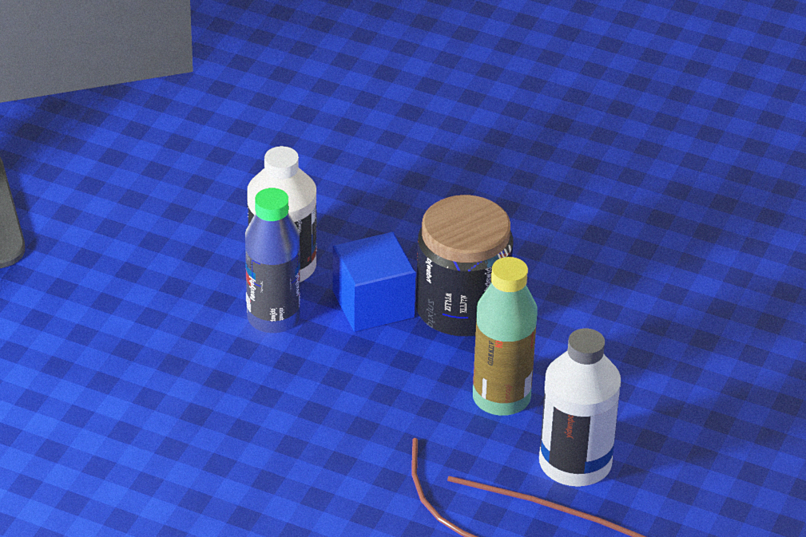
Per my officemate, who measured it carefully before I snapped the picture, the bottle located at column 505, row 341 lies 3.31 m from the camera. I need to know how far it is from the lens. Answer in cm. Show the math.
Depth ~ 331.0 cm (as stated)
Answer: 331.0 cm
